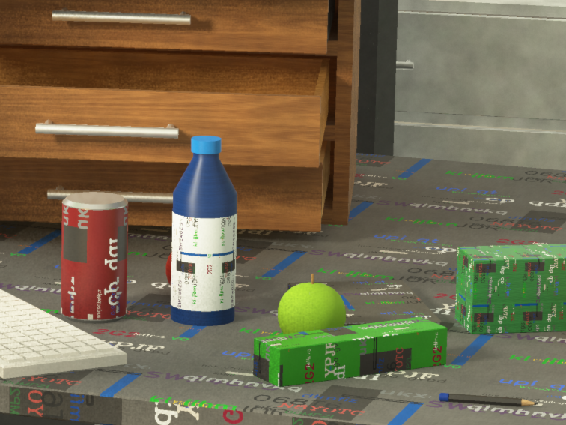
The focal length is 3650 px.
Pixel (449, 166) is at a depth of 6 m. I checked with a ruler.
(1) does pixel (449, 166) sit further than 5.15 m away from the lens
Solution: Yes.
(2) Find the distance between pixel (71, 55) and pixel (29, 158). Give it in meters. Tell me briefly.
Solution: The Euclidean distance from pixel (71, 55) to pixel (29, 158) measures 0.28 m.
